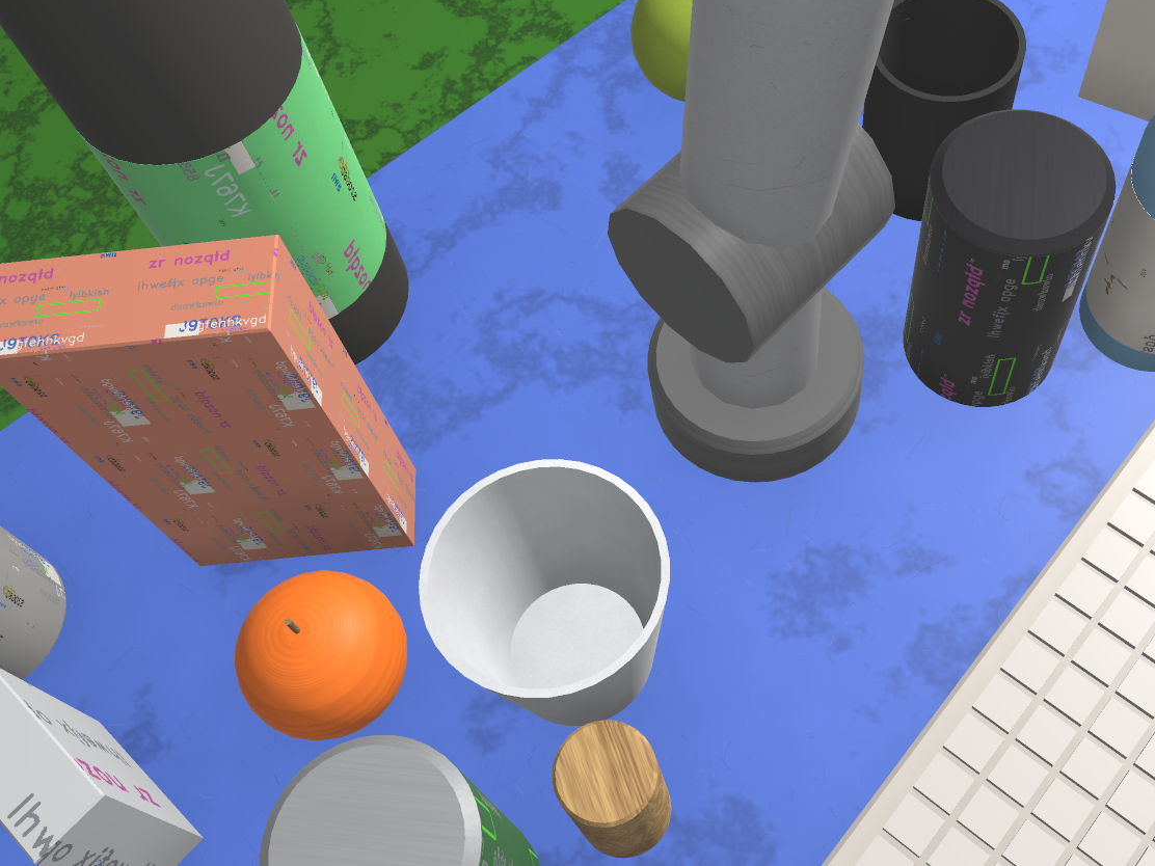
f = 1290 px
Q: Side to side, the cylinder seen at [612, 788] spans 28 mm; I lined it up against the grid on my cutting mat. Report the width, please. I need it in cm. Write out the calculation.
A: True span ≈ 2.8 cm, as given
There's nothing to calculate: the width is 2.8 cm.
